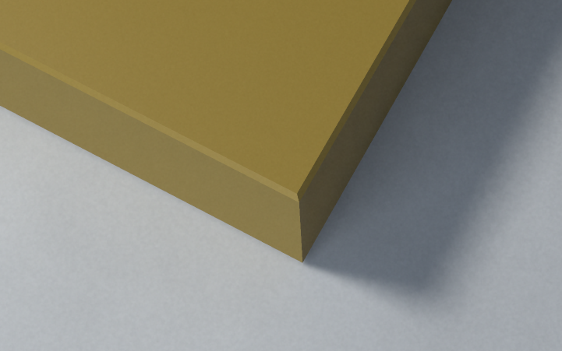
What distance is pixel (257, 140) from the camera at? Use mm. 201 mm.
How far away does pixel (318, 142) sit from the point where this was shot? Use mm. 200 mm.
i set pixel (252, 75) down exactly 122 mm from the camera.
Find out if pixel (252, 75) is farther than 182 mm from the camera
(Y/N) N.
